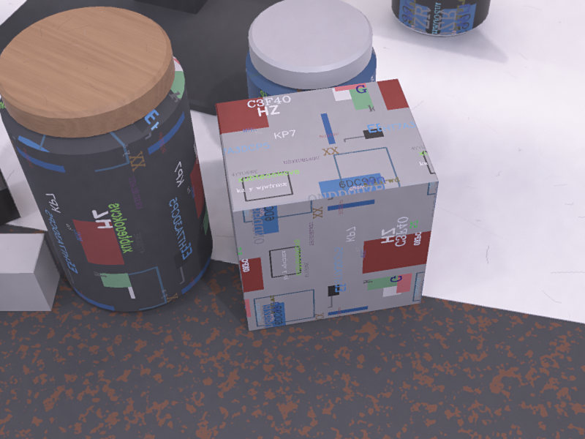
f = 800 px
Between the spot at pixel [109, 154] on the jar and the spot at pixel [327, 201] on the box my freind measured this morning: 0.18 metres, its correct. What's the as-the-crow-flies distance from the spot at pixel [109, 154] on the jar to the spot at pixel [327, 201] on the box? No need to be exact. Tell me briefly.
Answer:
The answer is 0.18 metres.
